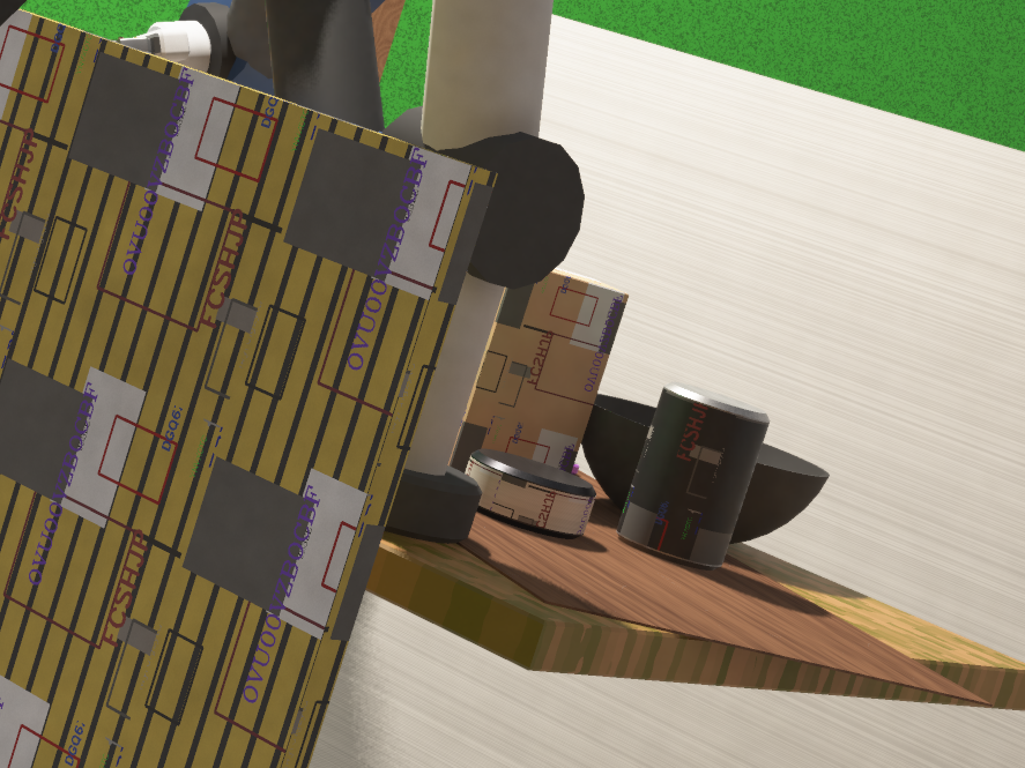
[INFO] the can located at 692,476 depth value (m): 1.9
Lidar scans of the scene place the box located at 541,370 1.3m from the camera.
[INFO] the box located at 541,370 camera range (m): 1.3
